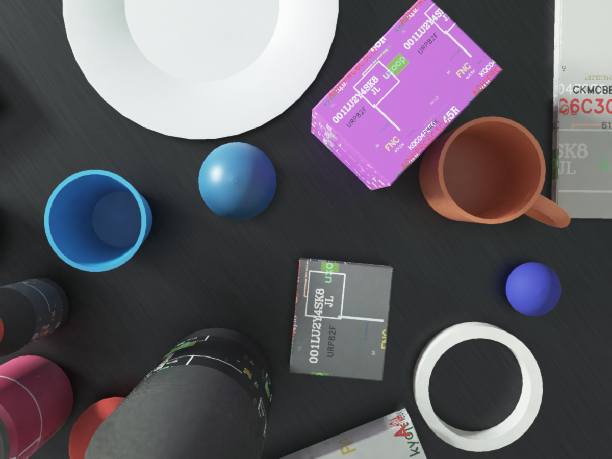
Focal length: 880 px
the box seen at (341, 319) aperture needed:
6.9 centimetres
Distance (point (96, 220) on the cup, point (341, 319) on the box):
20 centimetres
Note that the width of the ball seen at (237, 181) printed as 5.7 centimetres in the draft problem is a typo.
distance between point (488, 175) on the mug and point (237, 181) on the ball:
19.4 centimetres
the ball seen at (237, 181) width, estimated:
5.5 centimetres
